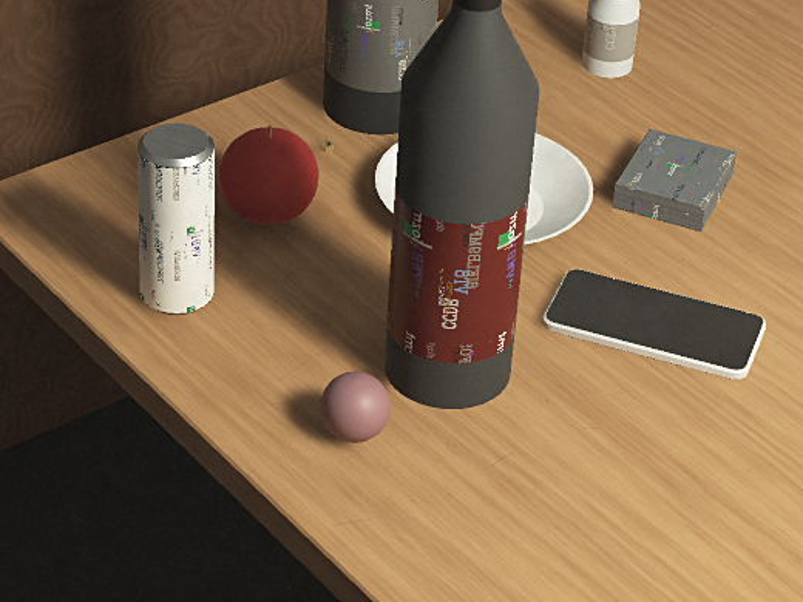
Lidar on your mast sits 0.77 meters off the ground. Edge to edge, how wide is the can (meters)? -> 0.05 meters
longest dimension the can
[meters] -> 0.14 meters
